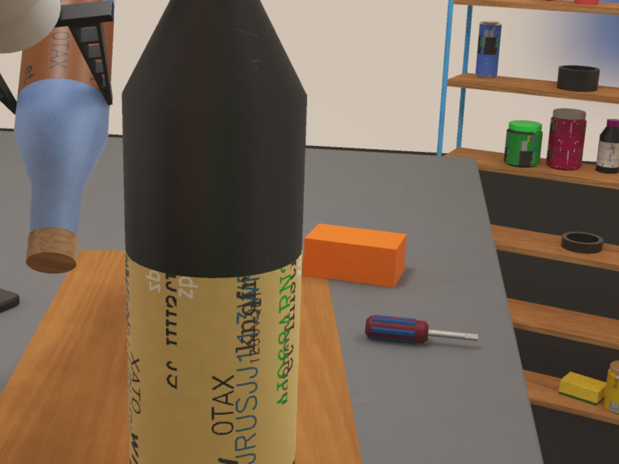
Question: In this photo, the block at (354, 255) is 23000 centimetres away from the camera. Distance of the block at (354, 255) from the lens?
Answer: It looks closer to 87.4 centimetres, so I'd double-check that 23000 centimetres.

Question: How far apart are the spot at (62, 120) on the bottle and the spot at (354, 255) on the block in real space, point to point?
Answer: Roughly 34.9 centimetres.

